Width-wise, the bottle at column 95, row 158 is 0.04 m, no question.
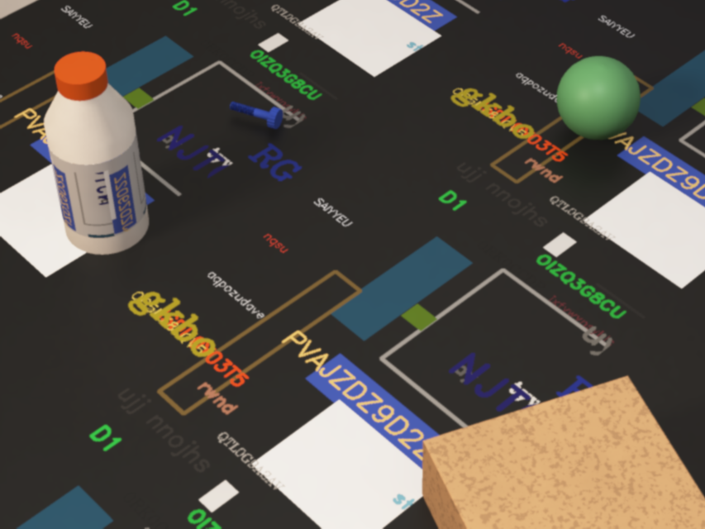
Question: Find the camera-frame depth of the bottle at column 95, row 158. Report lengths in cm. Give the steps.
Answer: Real size = 4.0 cm (your figure)
Edges: (51, 161), (137, 144)
Size in pixels = sqrt((137 - 51)^2 + (161 - 144)^2) = 88 px
Focal length ≈ 1650 px
Distance = focal length * real size / size in pixels = 1650 * 4.0 / 88 = 75.0 cm
